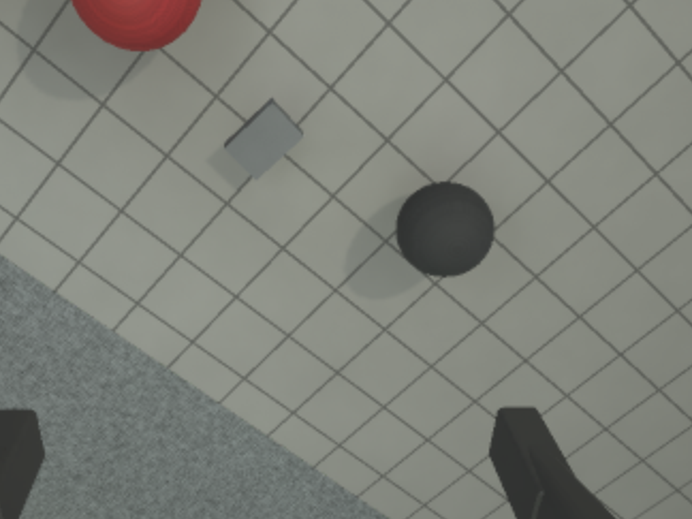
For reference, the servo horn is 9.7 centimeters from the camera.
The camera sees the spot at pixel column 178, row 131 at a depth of 37 centimeters.
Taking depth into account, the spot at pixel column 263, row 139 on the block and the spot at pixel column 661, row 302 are 30 centimeters apart.
